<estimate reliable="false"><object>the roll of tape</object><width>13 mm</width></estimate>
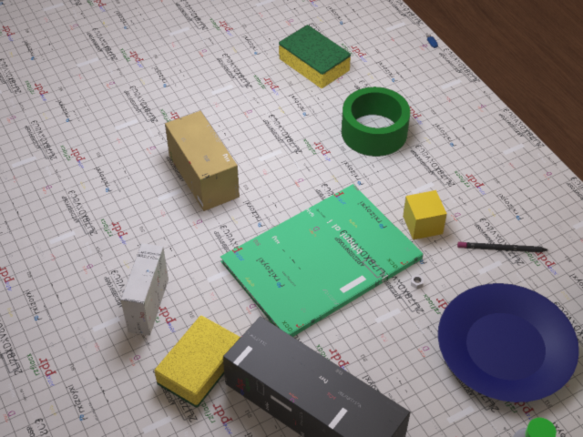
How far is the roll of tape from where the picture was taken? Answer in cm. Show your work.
Real size ≈ 9.8 cm
Endpoints: (341, 119), (408, 124)
Apparent size = √((408 − 341)² + (124 − 119)²) = 67 px
Focal length ≈ 960 px
Distance from the camera = focal length × real size / apparent size = 960 × 9.8 / 67 = 140.4 cm
